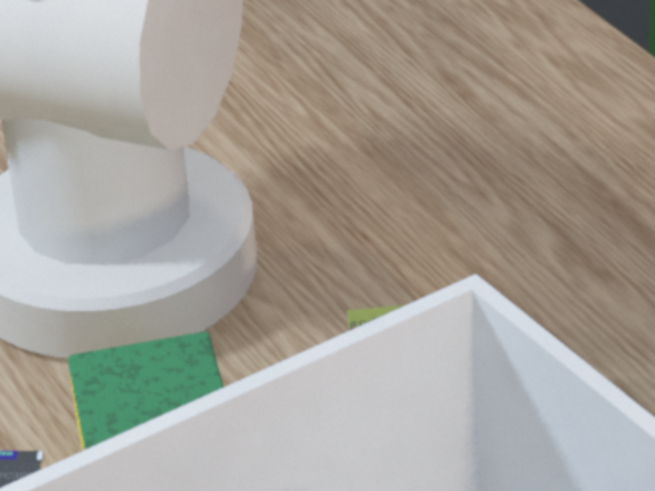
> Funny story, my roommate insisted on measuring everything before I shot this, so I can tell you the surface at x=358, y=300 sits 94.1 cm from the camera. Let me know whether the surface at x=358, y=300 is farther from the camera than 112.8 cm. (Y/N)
N
